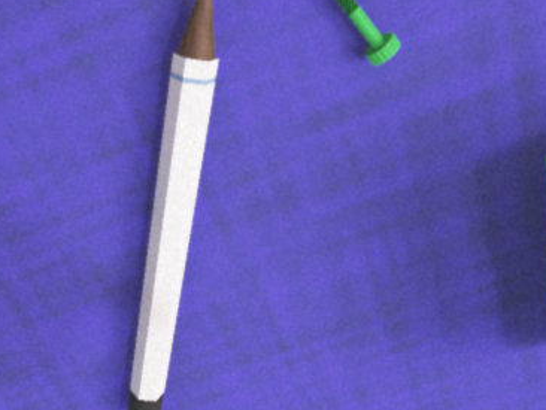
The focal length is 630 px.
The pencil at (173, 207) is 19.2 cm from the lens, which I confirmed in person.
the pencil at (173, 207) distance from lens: 19.2 cm
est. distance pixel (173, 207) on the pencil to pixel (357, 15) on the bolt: 7.4 cm
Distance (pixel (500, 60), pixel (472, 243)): 6.2 cm
